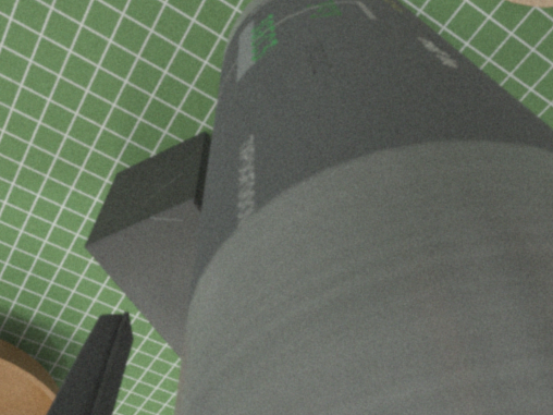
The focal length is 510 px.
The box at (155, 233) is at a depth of 15.3 cm.
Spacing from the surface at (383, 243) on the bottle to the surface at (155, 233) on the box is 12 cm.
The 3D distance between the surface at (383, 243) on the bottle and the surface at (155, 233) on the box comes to 12 cm.
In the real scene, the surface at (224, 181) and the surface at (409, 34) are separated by 4.9 cm, point to point.
